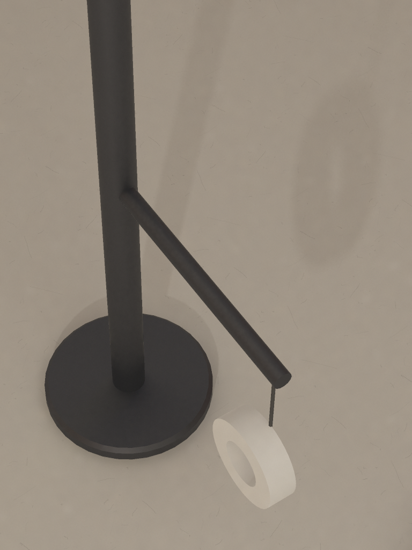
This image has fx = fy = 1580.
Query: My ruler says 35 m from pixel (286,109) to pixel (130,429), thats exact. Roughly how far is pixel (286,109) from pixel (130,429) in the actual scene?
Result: 35 m can't be right. It looks like about 35.2 centimeters.
